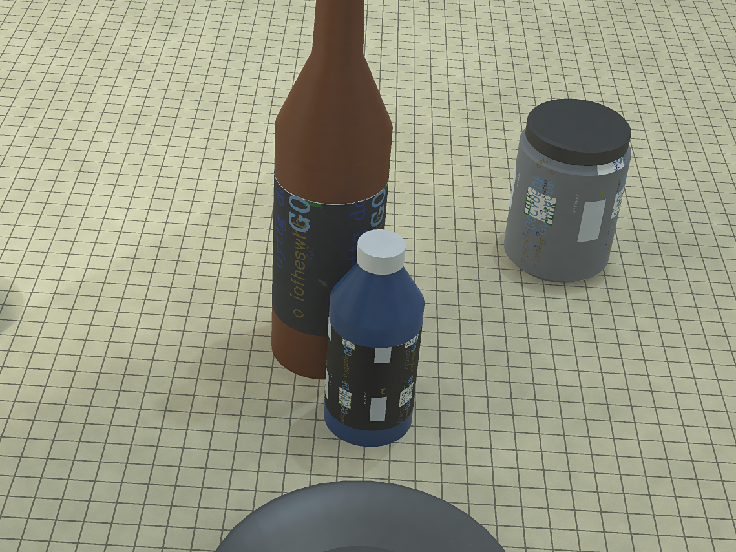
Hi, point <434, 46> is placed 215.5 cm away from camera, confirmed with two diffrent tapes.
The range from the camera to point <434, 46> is 215.5 cm.
